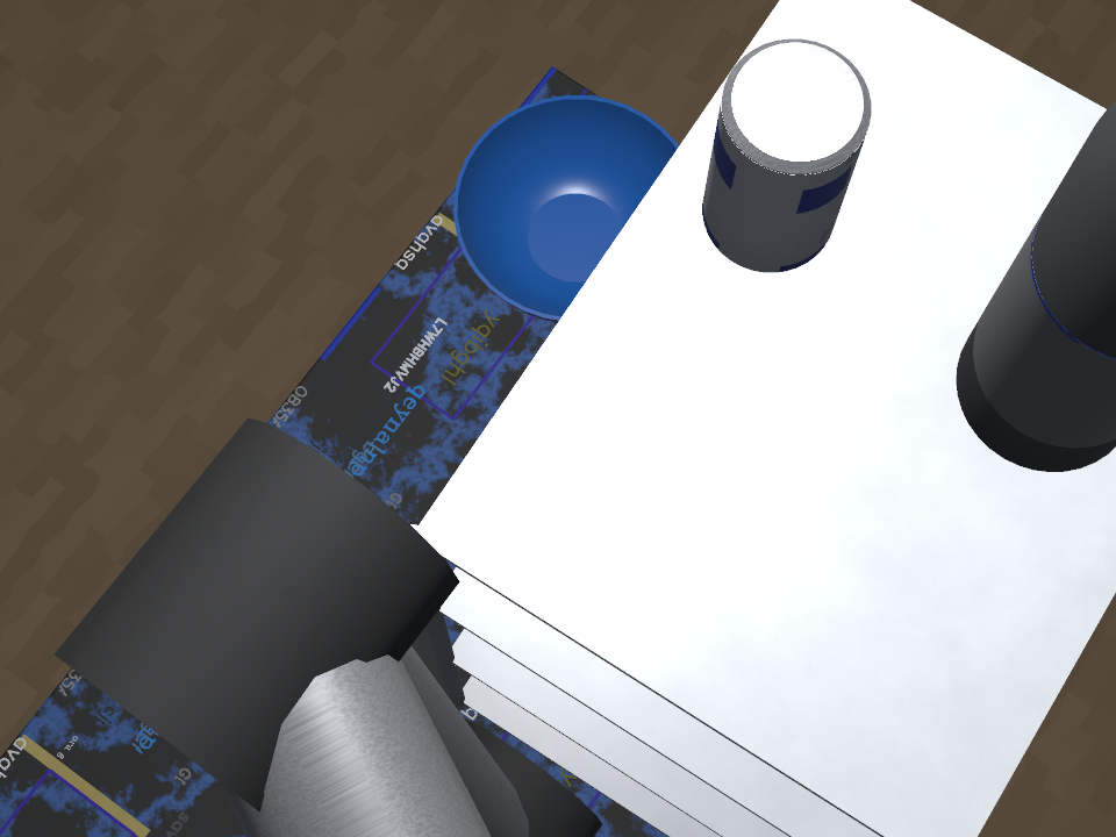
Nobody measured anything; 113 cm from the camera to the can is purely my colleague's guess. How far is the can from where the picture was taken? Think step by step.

Real span ≈ 6.4 cm
Endpoints: (714, 133), (850, 178)
Apparent span = √((850 − 714)² + (178 − 133)²) = 143 px
Focal length ≈ 1920 px
Distance = focal length × real span ÷ apparent span = 1920 × 6.4 ÷ 143 = 85.9 cm
